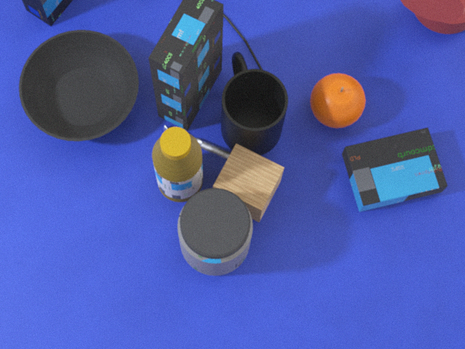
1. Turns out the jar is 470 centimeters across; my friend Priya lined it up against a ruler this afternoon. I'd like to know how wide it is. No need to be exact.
It looks closer to 7 centimeters, so I'd double-check that 470 centimeters.
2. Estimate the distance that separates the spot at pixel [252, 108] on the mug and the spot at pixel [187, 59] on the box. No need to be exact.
18 centimeters
